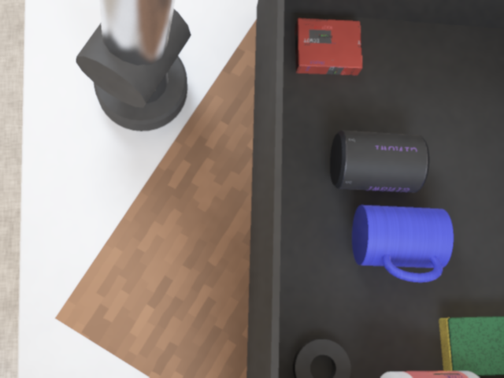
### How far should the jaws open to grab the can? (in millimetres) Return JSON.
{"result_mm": 71}

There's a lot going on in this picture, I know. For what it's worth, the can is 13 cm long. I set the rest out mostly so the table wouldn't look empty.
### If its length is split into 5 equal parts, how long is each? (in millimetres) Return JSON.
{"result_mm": 26}

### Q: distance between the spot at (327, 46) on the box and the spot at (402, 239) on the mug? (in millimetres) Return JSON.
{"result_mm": 299}

